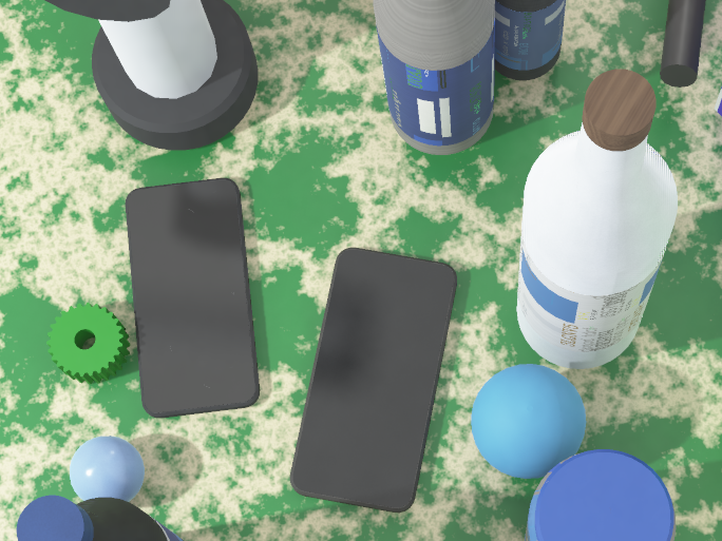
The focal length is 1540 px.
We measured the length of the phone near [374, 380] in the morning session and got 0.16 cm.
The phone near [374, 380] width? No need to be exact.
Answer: roughly 0.08 m
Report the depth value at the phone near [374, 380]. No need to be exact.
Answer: roughly 0.92 m
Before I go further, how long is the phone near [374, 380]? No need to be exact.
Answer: It looks closer to 0.16 m, so I'd double-check that 0.16 cm.
